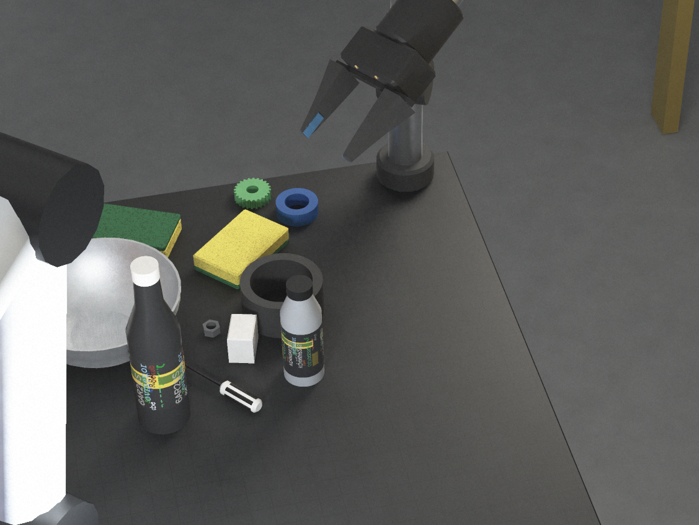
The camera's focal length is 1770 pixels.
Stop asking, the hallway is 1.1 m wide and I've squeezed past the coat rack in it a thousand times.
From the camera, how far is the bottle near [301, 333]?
2.01 m.

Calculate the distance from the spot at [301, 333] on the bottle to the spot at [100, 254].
They're about 0.31 m apart.

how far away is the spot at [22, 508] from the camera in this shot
1.66 m.

